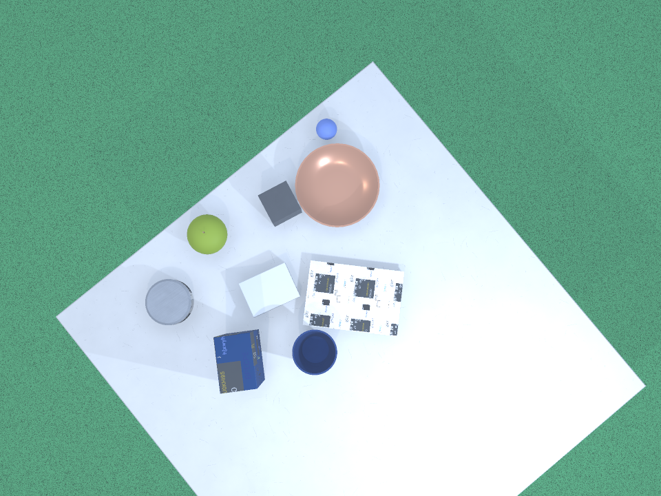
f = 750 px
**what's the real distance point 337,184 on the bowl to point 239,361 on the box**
0.39 m

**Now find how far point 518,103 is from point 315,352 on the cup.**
1.04 m

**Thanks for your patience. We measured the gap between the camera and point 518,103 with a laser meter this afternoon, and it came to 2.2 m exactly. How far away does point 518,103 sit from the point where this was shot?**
2.2 m

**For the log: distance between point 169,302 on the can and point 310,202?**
0.34 m

